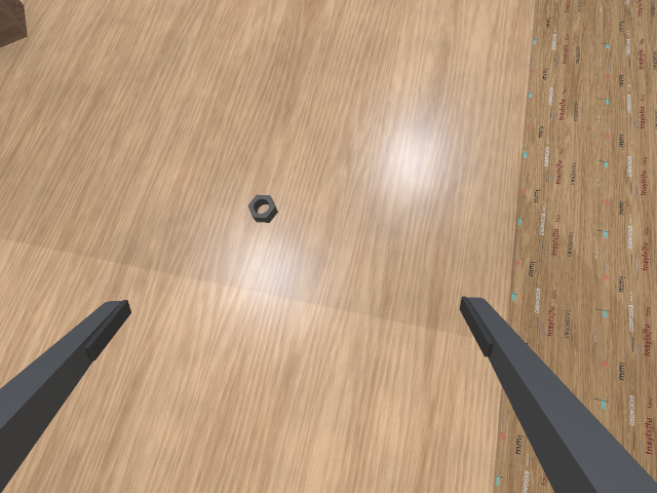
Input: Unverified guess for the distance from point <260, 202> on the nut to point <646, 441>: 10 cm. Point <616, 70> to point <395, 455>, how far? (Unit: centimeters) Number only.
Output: 131
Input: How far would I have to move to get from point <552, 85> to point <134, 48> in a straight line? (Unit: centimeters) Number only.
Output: 114
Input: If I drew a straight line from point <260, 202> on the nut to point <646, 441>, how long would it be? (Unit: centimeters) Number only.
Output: 97
